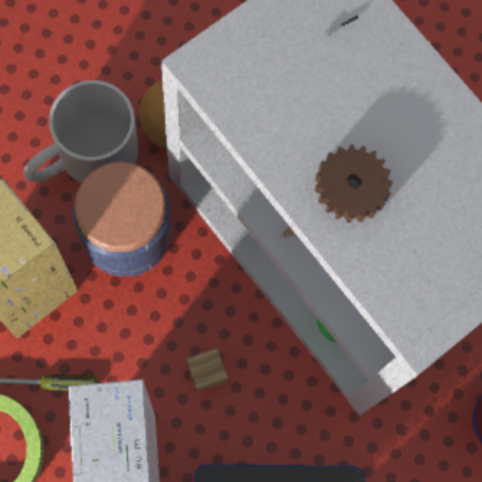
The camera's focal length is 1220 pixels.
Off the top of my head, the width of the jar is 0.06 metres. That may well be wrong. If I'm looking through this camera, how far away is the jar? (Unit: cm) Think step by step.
Real size: about 8.1 cm
Edge pixels: (74, 219), (170, 219)
Size in pixels = 170 - 74 = 96 px
Distance = focal length * real size / size in pixels = 1220 * 8.1 / 96 = 102.9 cm
